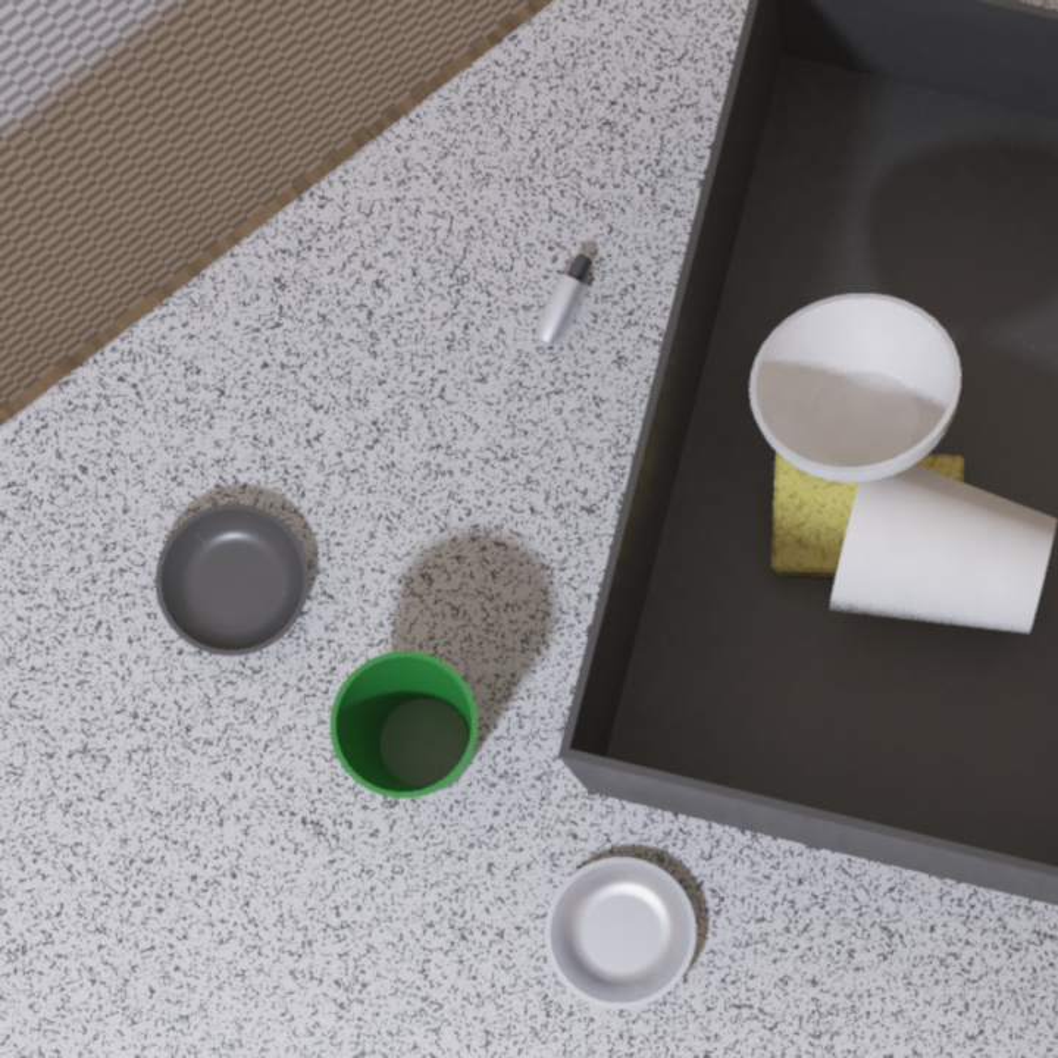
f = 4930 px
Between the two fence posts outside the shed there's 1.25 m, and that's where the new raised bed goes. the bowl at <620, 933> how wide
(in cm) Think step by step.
Distance from the camera ≈ 249.0 cm
Edges: (553, 966), (687, 899)
Span in the image = √((687 - 553)² + (966 - 899)²) = 150 px
Actual span = distance from the camera × span in the image / focal length = 249.0 × 150 / 4930 = 7.6 cm
